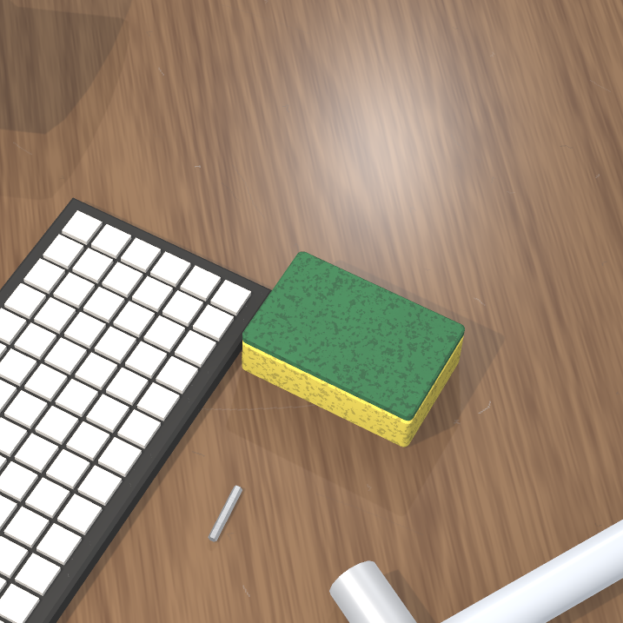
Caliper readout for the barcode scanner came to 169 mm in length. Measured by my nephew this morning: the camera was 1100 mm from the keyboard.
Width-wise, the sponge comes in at 80 mm.
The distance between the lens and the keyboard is 1100 mm.
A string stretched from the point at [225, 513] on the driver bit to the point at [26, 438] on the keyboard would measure 124 mm.
